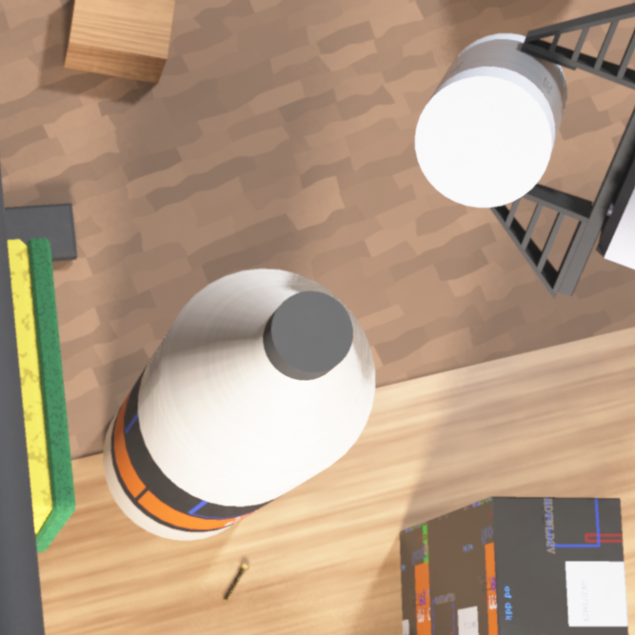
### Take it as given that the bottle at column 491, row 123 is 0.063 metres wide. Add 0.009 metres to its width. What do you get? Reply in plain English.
Going by the figure you gave, it's 0.072 metres.

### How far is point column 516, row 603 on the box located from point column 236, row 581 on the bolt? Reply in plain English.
From point column 516, row 603 on the box to point column 236, row 581 on the bolt it is 0.254 metres.

